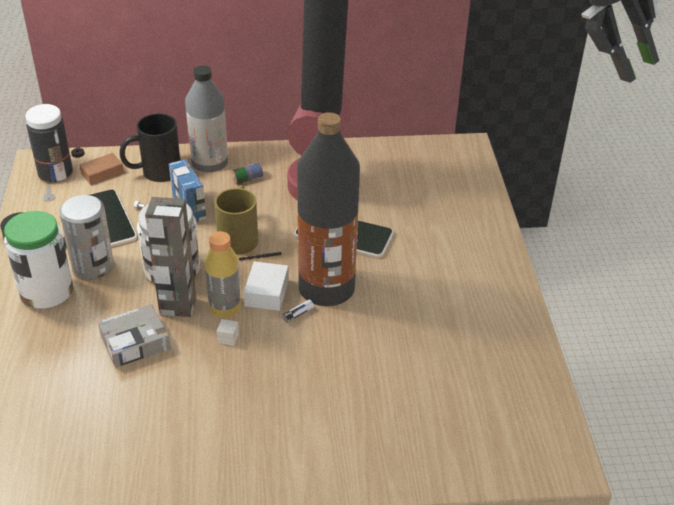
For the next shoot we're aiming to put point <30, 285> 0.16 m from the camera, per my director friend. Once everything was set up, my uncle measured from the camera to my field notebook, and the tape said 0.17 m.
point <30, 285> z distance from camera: 1.44 m
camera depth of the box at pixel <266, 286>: 1.48 m
